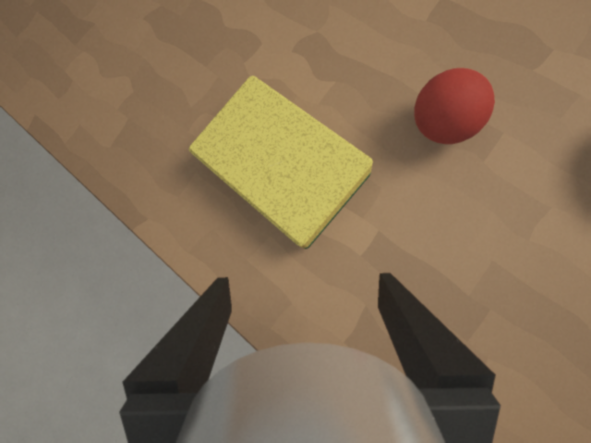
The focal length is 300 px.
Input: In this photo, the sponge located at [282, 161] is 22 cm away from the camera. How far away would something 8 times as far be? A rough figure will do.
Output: 176 cm.
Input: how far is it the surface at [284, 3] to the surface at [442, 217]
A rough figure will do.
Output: 24 cm.
